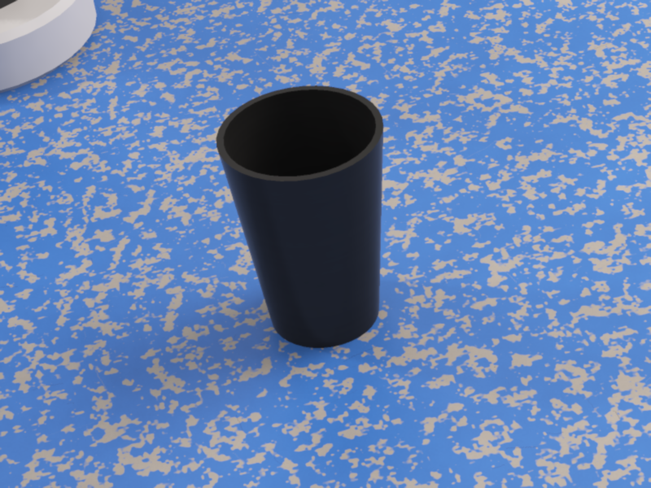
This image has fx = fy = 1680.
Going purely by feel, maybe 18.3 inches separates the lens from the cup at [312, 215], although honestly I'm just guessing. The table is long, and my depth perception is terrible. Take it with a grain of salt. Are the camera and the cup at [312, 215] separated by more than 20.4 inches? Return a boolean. true
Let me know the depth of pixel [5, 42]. 35 inches
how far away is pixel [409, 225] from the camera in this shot 30.5 inches
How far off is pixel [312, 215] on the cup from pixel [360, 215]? 0.9 inches
